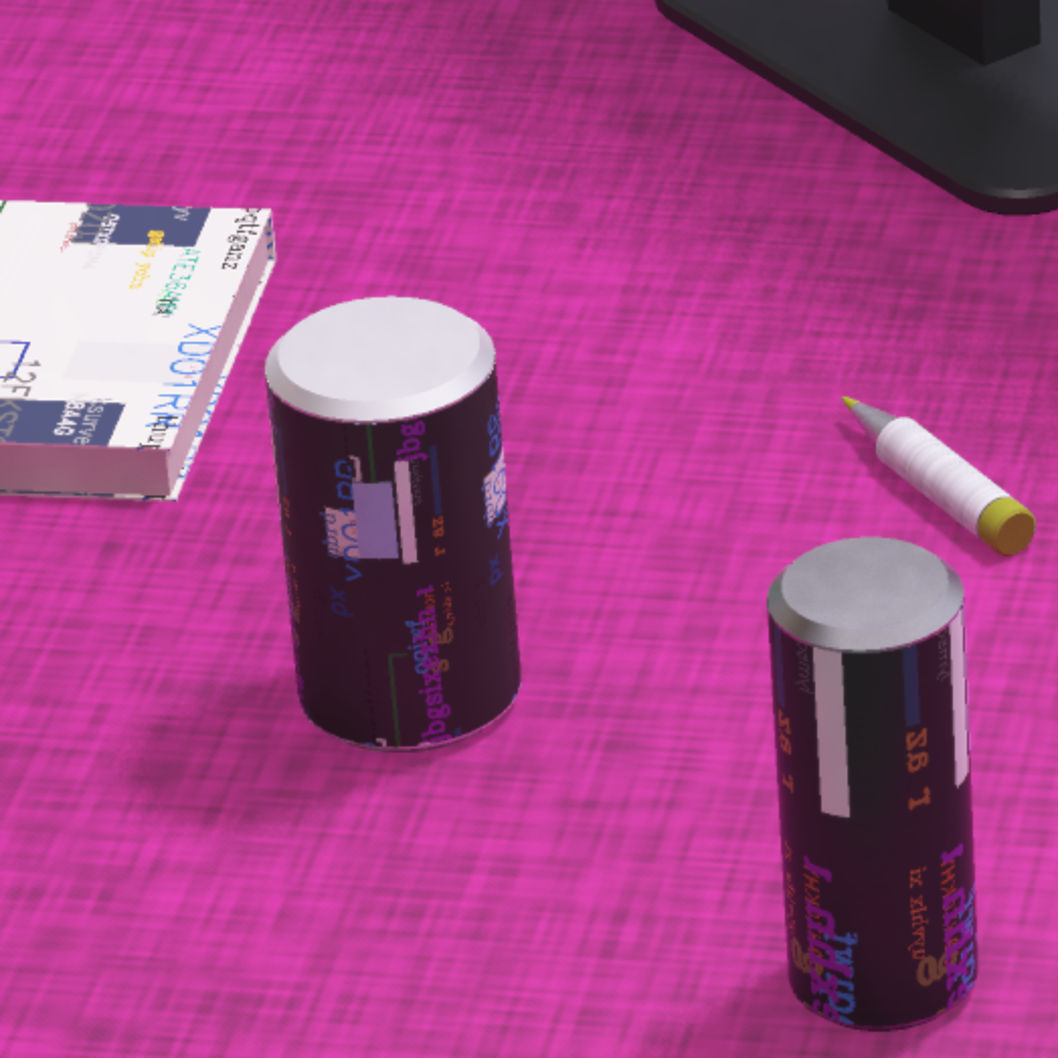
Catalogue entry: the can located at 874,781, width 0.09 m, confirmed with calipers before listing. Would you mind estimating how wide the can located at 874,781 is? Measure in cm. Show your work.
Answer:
Real size ~ 9.0 cm, as given
No estimate is needed, so the answer is 9.0 cm.
